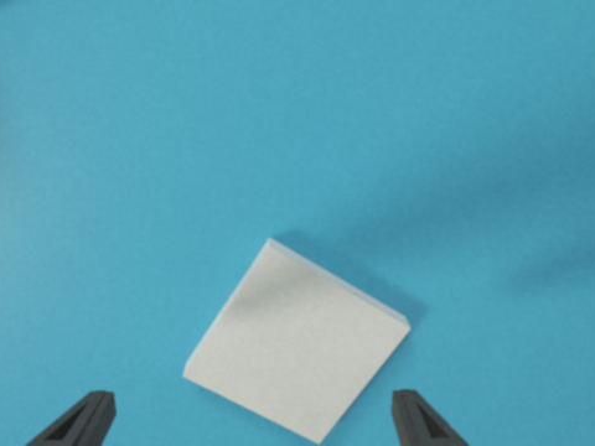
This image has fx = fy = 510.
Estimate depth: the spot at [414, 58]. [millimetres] approx. 162 millimetres
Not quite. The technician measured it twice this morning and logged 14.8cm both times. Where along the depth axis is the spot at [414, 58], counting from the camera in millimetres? 148 millimetres
